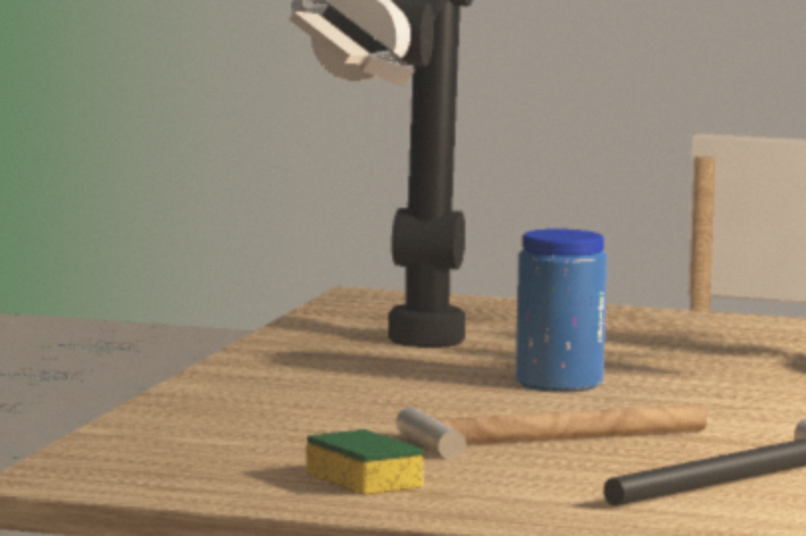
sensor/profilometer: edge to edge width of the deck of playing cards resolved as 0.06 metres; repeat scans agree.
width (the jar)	0.09 metres.
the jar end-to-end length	0.16 metres.
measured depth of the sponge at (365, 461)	3.22 metres.
